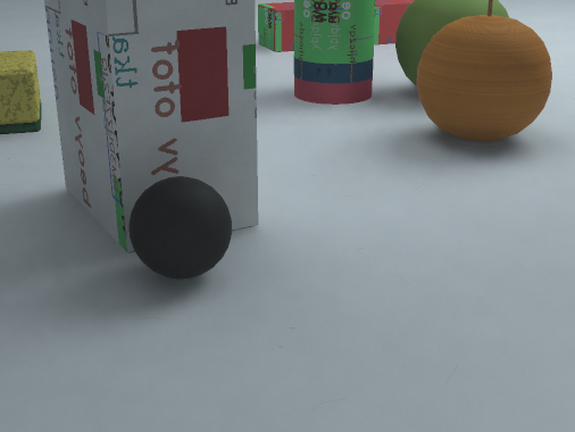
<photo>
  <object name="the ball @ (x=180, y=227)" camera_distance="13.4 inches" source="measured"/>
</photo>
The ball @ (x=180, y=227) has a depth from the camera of 13.4 inches.
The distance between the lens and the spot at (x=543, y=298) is 13.7 inches.
